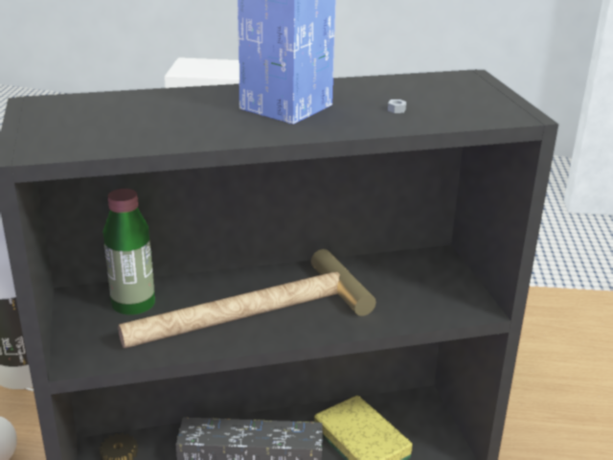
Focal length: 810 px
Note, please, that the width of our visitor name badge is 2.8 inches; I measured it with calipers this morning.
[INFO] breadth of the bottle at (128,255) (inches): 1.8
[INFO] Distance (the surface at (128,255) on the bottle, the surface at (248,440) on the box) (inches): 11.7
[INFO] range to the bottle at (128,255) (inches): 34.1
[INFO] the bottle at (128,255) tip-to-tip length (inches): 5.6
